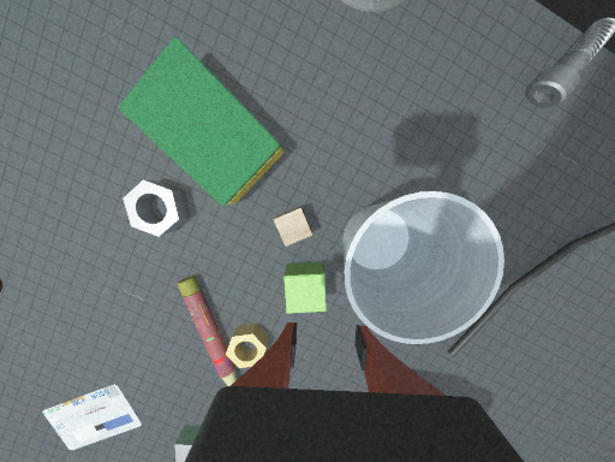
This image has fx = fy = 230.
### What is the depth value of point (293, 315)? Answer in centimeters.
22.1 cm

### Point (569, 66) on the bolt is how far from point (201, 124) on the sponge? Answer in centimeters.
26.6 cm

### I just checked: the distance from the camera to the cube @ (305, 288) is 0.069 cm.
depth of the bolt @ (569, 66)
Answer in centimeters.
16.7 cm

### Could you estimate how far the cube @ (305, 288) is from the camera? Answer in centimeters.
I think there's been a mix-up: it looks like 18.2 cm, not 0.069 cm.

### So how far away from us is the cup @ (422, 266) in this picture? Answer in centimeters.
18.2 cm

